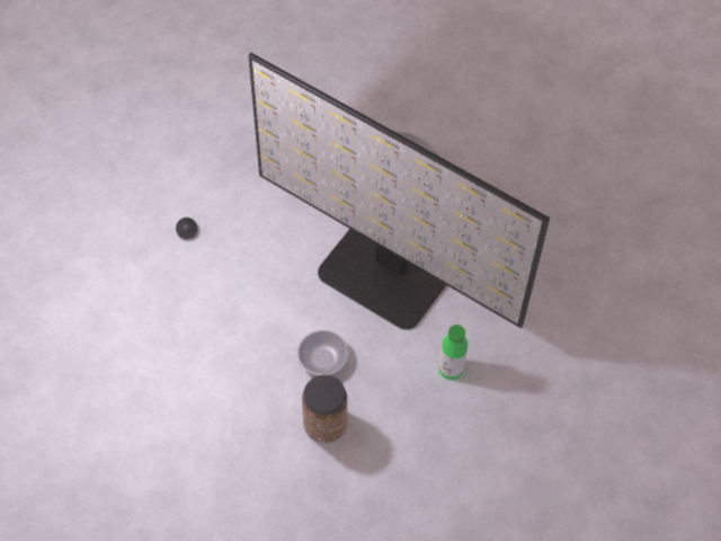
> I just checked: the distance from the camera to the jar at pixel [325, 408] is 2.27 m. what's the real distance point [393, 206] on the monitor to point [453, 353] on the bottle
0.28 m
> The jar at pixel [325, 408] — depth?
2.27 m
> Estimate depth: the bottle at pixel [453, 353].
2.35 m
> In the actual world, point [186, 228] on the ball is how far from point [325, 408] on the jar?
0.5 m
